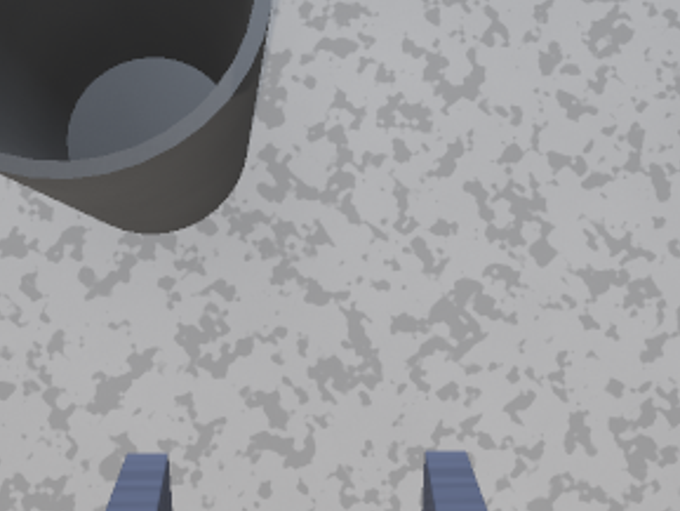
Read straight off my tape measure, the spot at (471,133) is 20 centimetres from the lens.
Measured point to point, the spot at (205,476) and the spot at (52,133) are 7 centimetres apart.
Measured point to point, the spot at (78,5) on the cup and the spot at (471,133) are 8 centimetres apart.
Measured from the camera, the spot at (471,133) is 20 centimetres away.
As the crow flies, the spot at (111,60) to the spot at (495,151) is 7 centimetres.
